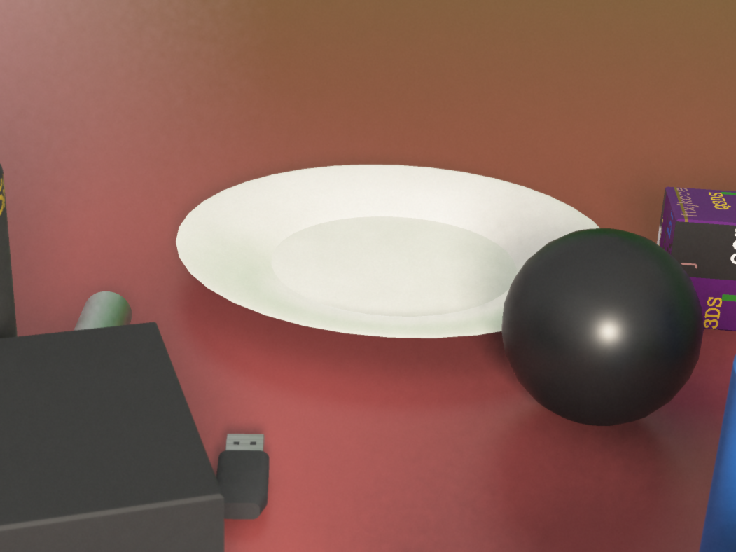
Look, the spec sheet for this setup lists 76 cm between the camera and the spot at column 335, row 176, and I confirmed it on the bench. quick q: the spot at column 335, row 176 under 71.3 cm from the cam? no
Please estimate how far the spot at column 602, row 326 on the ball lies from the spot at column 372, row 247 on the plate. approx. 22.1 cm
